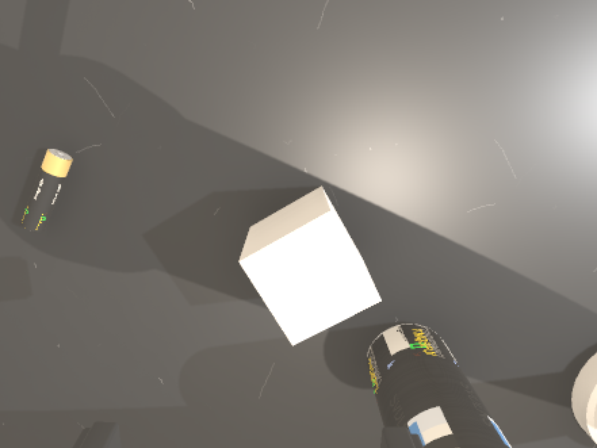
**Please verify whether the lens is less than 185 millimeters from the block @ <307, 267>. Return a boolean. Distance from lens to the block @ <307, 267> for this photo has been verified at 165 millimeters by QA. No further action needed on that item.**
true

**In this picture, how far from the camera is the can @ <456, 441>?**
~144 millimeters

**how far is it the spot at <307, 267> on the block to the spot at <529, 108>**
~116 millimeters

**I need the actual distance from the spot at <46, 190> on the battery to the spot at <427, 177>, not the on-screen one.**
~163 millimeters

